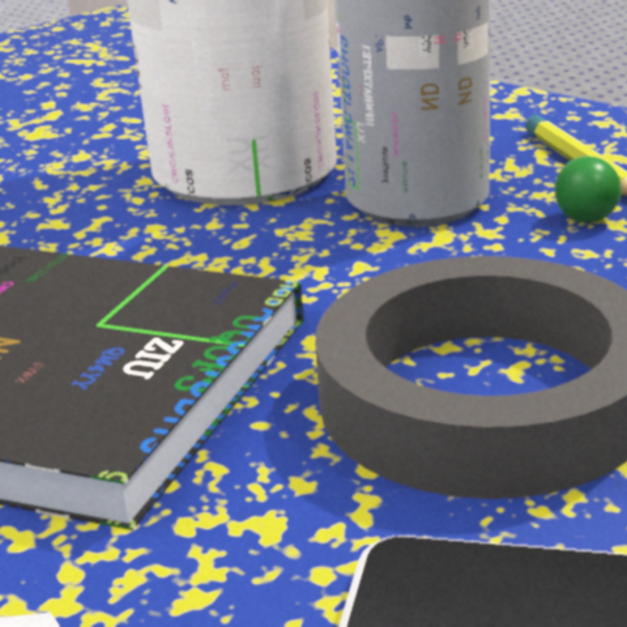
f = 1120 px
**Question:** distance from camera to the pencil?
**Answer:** 531 millimetres

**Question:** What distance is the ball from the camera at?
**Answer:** 458 millimetres

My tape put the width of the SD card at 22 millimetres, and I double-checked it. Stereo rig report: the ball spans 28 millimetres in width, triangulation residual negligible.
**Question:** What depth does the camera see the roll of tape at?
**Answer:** 309 millimetres

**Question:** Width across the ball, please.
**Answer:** 28 millimetres

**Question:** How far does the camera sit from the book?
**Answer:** 355 millimetres

